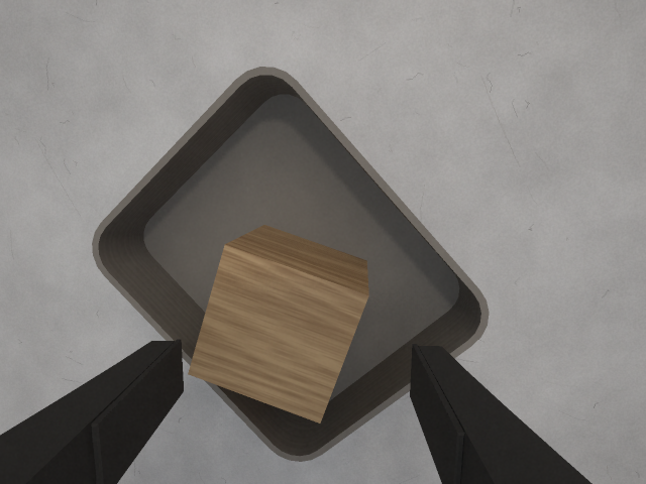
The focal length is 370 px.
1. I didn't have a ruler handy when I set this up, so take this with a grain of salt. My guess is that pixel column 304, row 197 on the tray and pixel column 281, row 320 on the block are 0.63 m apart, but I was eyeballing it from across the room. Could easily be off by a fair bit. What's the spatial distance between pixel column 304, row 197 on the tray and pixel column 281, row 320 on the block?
Looks like 0.057 m.
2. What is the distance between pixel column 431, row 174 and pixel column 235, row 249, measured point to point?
approx 0.084 m
